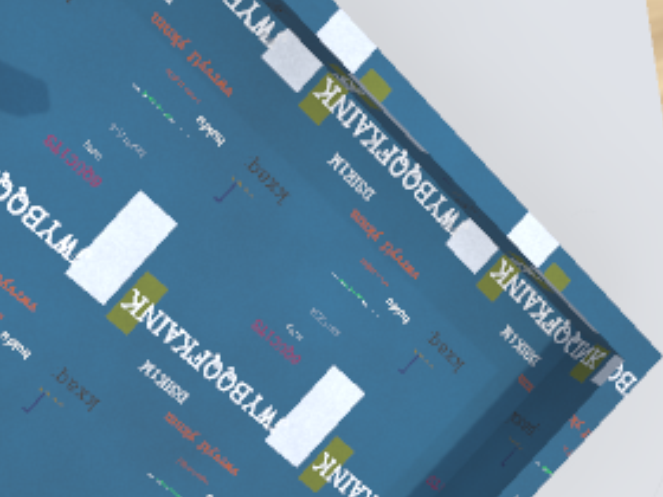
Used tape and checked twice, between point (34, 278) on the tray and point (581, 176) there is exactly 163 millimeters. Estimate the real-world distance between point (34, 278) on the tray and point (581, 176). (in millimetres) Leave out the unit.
163

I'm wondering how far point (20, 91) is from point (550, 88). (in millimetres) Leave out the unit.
151

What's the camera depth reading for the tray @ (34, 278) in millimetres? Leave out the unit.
333

